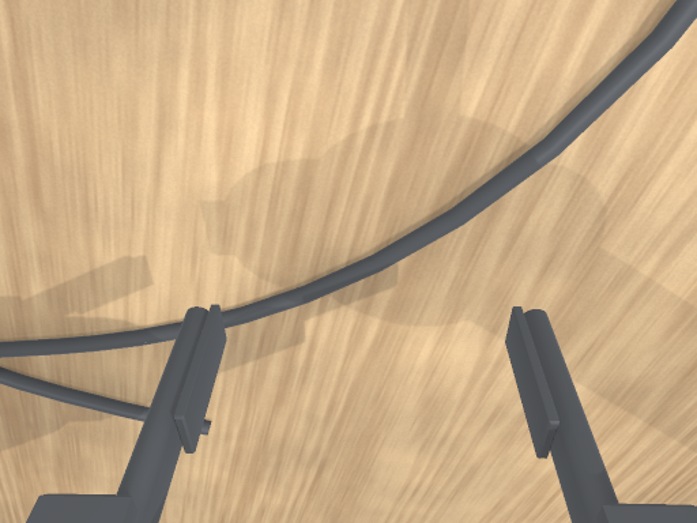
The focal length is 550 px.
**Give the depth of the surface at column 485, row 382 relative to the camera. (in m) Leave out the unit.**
0.23

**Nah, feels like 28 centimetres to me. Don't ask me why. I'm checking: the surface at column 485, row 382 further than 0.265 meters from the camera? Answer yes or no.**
no

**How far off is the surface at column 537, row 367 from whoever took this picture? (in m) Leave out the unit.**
0.128

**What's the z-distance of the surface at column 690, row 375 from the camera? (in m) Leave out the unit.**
0.221

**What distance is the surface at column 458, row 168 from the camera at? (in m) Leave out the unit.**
0.17

